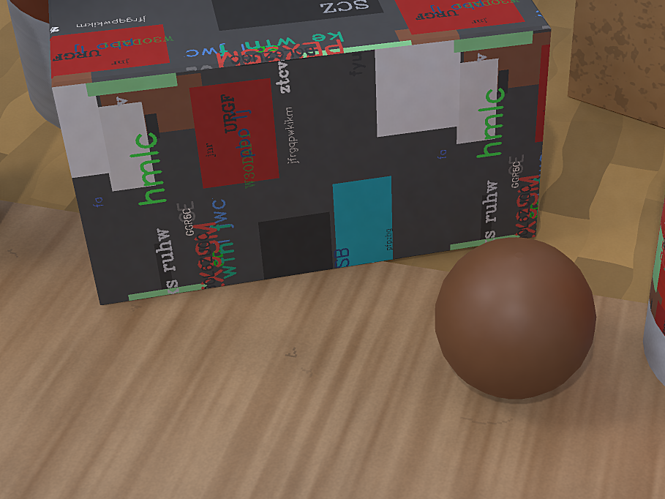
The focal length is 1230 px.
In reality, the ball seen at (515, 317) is 3.8 centimeters wide.
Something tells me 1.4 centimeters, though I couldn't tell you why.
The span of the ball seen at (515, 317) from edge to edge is 3.8 centimeters.
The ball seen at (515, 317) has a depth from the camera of 28.3 centimeters.
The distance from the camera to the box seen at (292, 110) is 31 centimeters.
